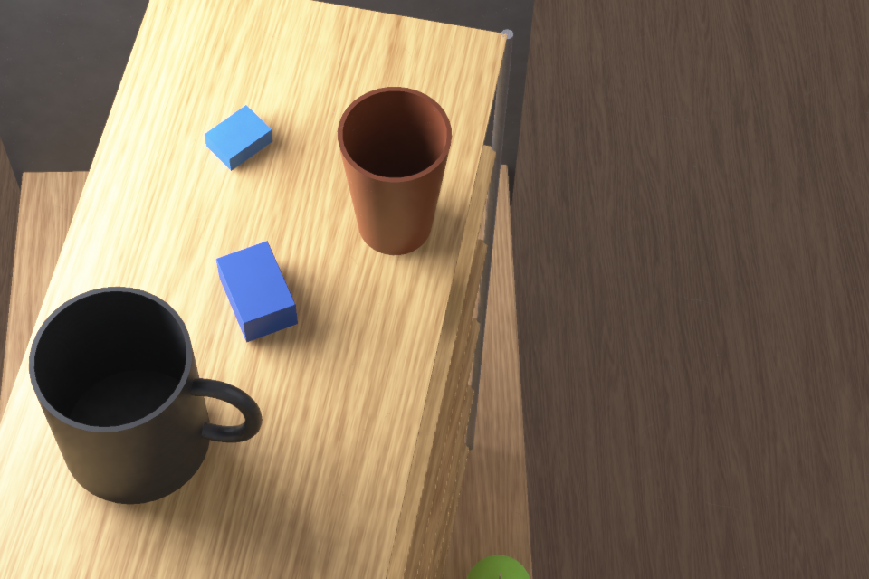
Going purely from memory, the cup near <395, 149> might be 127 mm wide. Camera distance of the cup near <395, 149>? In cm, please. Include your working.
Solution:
Physical span ≈ 5.8 cm
Opposite edges: (345, 170), (444, 170)
Span in the image = 444 − 345 = 99 px
Focal length ≈ 1710 px
Distance = focal length × physical span / span in the image = 1710 × 5.8 / 99 = 100.2 cm
